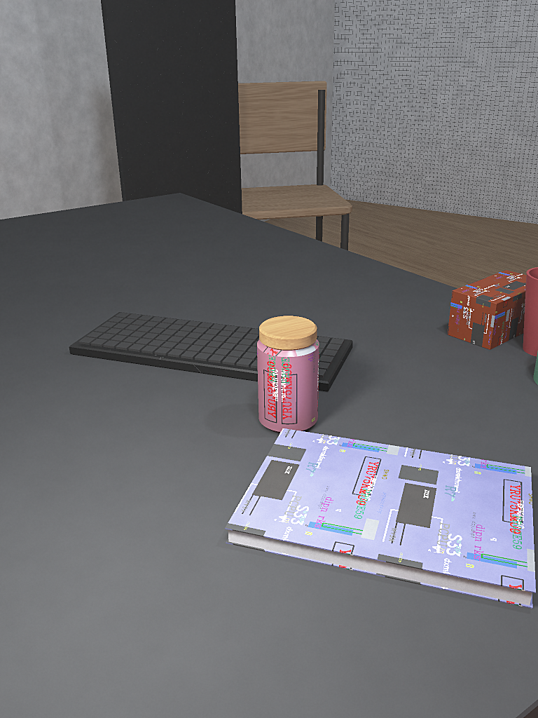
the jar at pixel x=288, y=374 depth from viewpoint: 68.3 centimeters.
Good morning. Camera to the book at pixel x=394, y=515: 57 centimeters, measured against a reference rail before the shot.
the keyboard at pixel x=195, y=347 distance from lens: 88.2 centimeters.
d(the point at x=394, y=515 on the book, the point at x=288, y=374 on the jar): 18.2 centimeters.
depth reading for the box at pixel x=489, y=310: 88.3 centimeters.
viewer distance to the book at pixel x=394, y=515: 57 centimeters.
